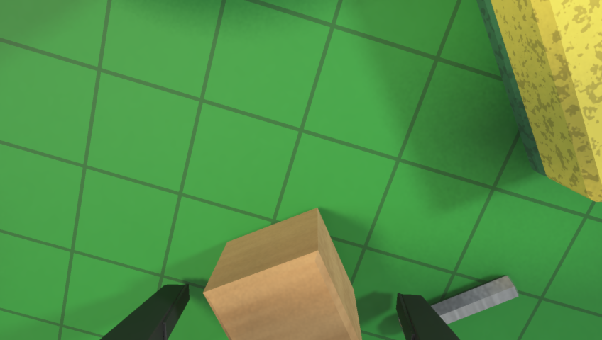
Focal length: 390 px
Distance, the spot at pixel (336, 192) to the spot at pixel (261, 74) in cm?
That's roughly 3.7cm.

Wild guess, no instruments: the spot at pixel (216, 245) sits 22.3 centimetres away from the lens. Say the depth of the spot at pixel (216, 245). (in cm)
I'd say 11.2cm.

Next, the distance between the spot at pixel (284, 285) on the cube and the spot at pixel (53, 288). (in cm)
My estimate is 8cm.

